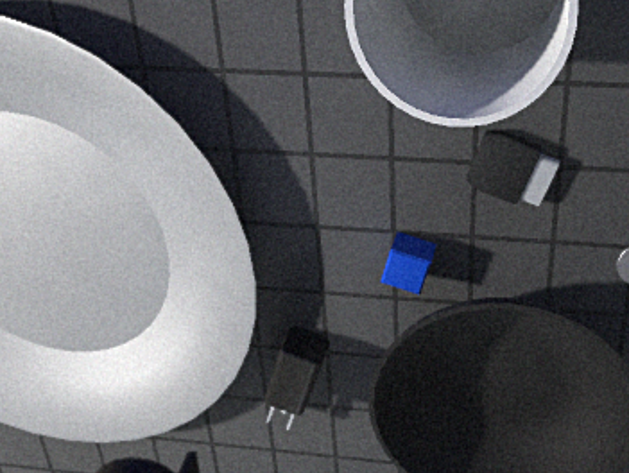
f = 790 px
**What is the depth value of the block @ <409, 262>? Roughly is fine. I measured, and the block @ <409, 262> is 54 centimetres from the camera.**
54 centimetres.

